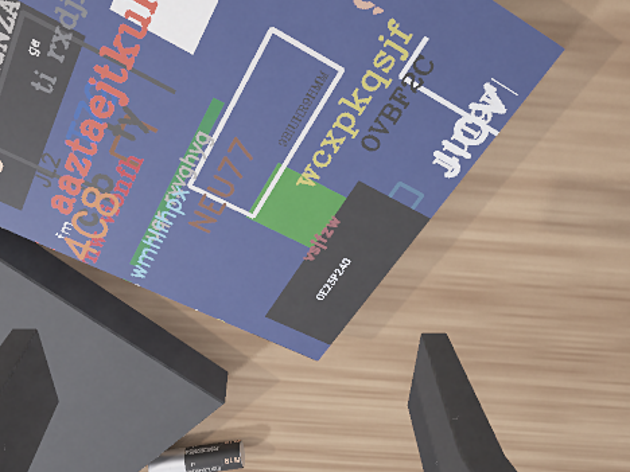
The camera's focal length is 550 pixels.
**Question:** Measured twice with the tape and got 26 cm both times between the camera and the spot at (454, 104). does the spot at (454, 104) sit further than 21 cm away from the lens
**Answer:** Yep.

